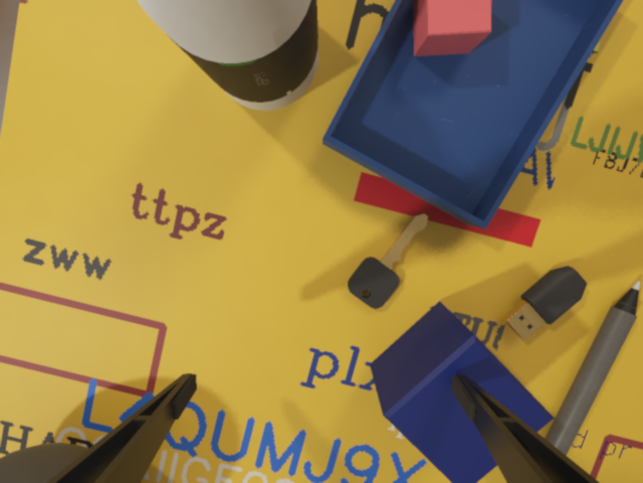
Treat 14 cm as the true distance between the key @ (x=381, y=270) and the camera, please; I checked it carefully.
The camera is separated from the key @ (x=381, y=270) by 14 cm.
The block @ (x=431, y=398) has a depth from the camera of 11.2 cm.
